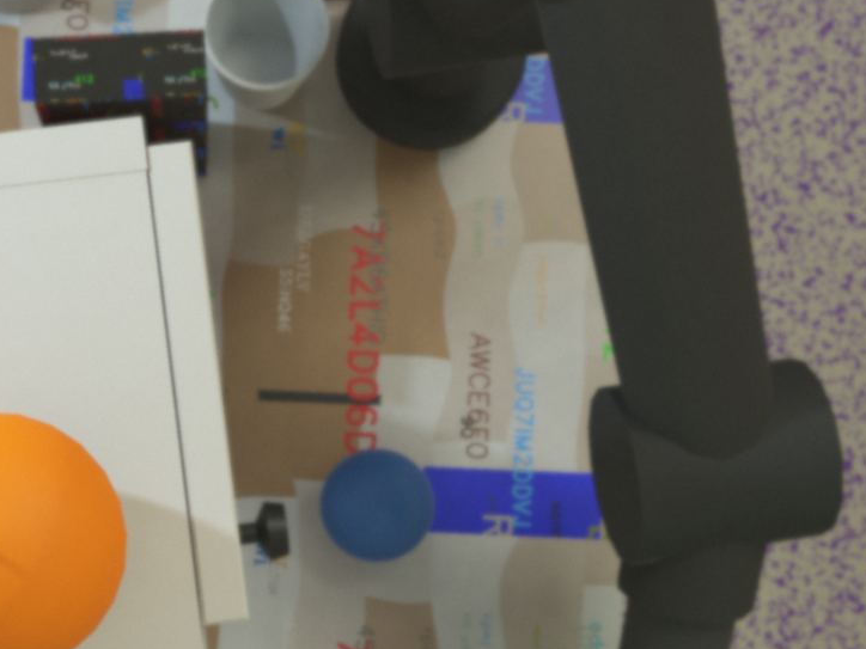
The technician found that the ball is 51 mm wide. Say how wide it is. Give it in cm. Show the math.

Physical span ≈ 5.1 cm, as given
So the width is 5.1 cm.
